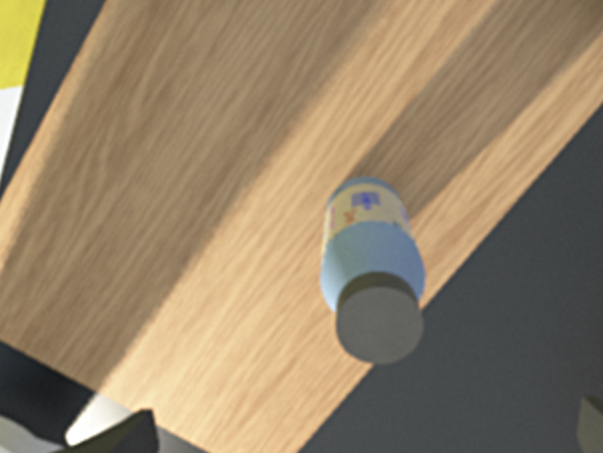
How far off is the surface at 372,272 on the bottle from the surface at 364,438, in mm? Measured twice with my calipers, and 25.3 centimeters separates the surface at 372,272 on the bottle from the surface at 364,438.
253 mm

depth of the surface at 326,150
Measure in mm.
about 363 mm

